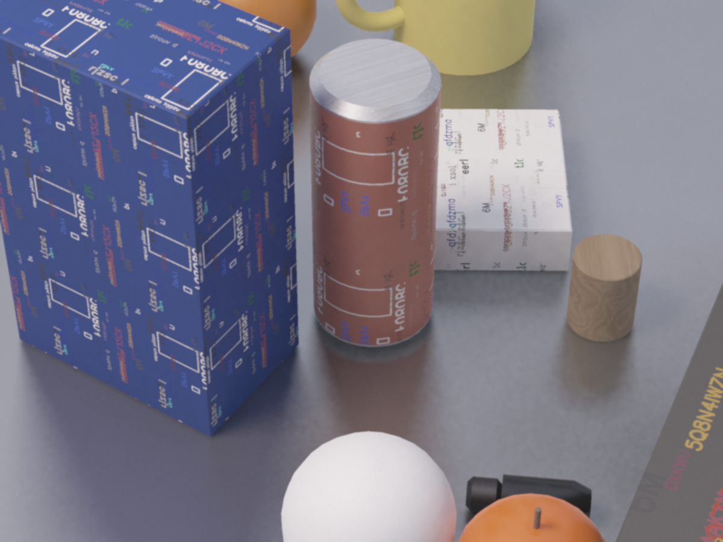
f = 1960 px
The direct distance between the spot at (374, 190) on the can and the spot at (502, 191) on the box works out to 120 mm.
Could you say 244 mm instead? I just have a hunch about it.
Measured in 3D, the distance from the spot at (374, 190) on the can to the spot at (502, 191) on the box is 120 mm.
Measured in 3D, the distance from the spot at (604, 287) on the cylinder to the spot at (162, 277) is 195 mm.
